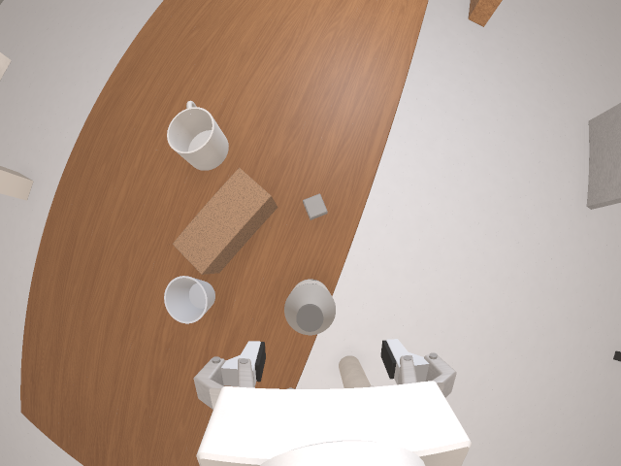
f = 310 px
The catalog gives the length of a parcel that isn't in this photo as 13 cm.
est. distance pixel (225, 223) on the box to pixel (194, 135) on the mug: 22.9 cm
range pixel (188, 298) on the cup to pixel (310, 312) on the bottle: 29.7 cm
